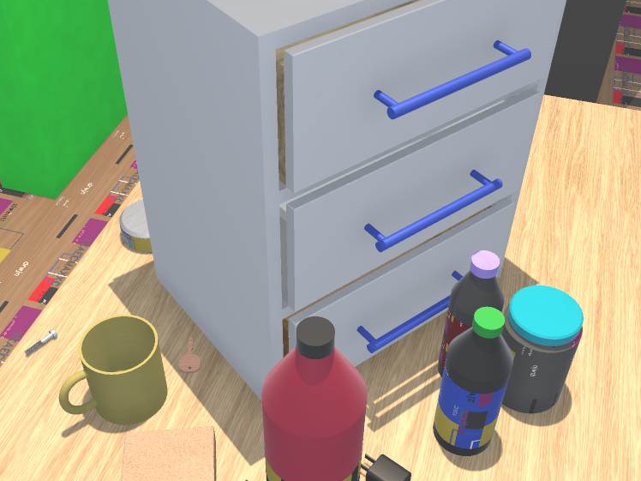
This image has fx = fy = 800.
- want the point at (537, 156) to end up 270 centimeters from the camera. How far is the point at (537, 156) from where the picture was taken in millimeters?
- 1301 mm
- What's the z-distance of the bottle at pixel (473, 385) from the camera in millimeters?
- 804 mm
